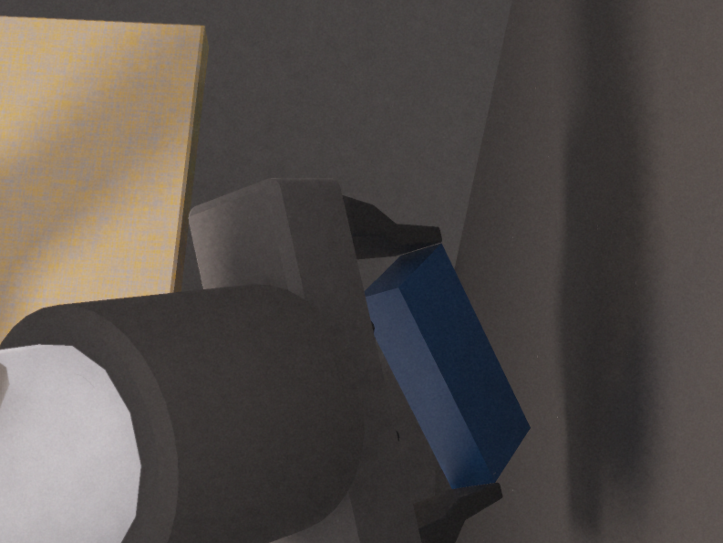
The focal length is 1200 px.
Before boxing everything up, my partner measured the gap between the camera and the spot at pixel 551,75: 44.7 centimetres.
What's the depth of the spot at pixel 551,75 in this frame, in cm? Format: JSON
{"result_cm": 44.7}
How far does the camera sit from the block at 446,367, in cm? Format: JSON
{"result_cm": 31.7}
